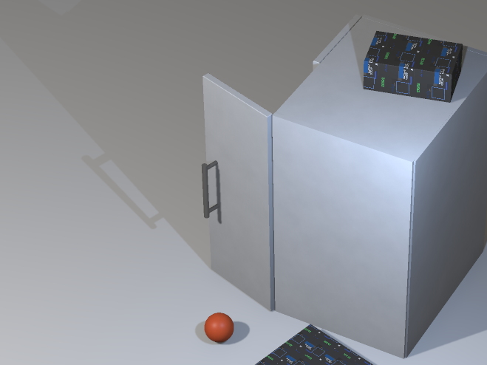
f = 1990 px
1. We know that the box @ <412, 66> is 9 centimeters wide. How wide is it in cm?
9 centimeters.
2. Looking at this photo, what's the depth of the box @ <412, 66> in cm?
282 centimeters.
